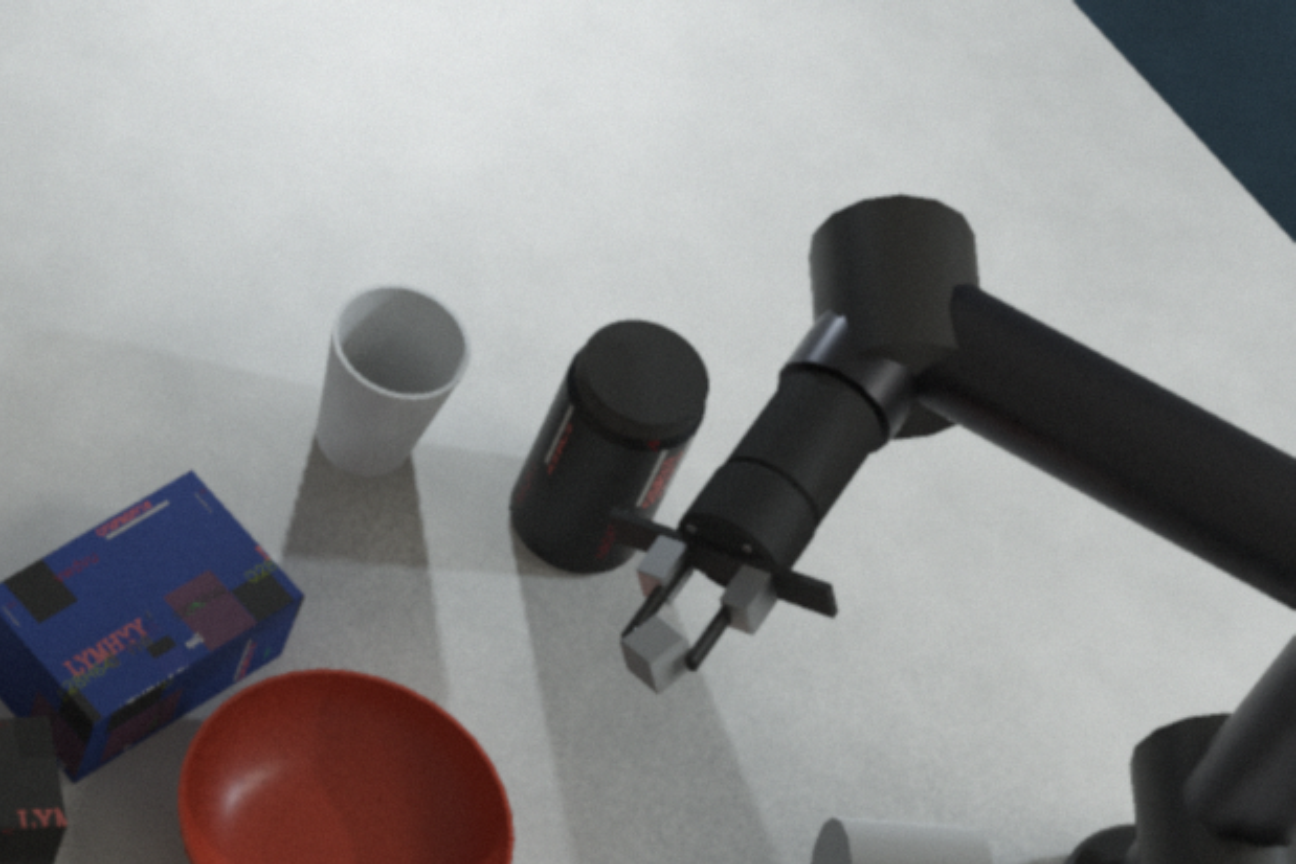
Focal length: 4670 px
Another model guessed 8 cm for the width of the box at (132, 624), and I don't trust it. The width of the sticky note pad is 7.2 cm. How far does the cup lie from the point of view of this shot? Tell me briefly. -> Looks like 274 cm.
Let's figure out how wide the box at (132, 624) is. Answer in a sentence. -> I'd put it at 12 cm.
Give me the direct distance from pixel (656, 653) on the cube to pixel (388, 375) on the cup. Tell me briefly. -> approx 40 cm
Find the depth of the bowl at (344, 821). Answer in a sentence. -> I'd estimate 260 cm.
